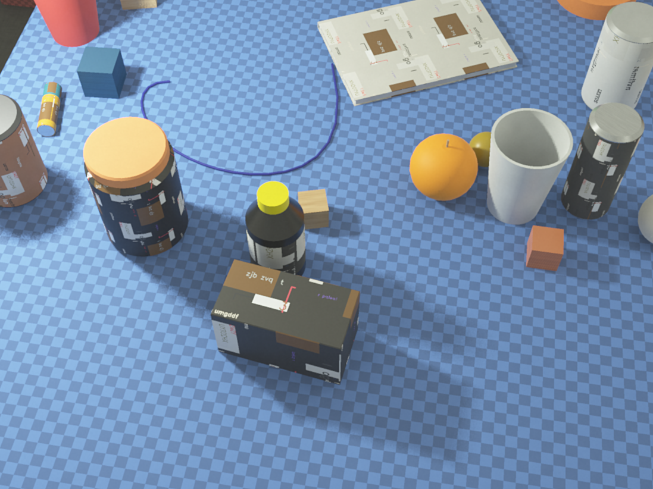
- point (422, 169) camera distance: 922 mm
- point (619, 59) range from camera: 961 mm
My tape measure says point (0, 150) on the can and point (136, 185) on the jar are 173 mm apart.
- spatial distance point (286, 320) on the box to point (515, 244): 294 mm
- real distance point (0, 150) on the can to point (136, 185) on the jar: 173 mm
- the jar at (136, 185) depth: 854 mm
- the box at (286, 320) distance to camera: 820 mm
